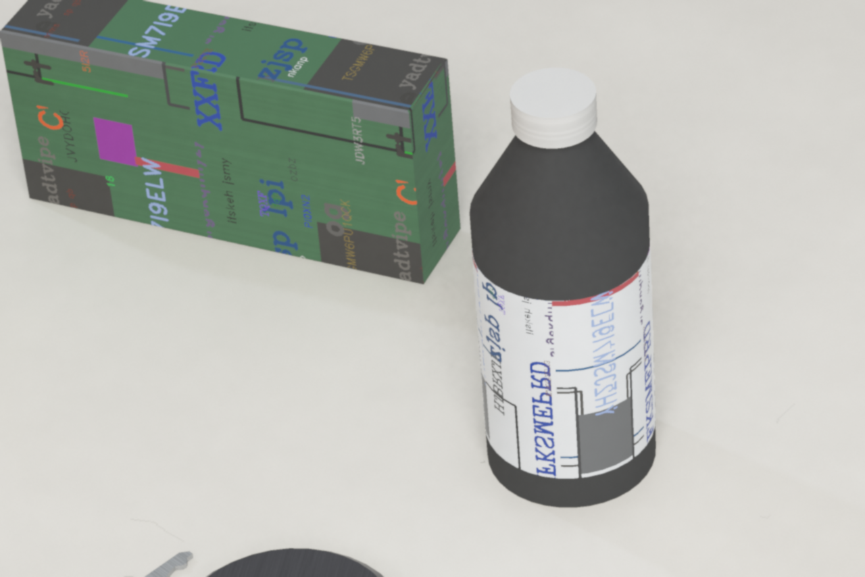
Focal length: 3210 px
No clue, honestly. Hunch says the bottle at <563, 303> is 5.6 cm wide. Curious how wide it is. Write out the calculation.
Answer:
Distance: about 115.4 cm
Opposite edges: (475, 293), (651, 281)
Size in the image = sqrt((651 - 475)^2 + (293 - 281)^2) = 176 px
Actual size = distance * size in the image / focal length = 115.4 * 176 / 3210 = 6.3 cm
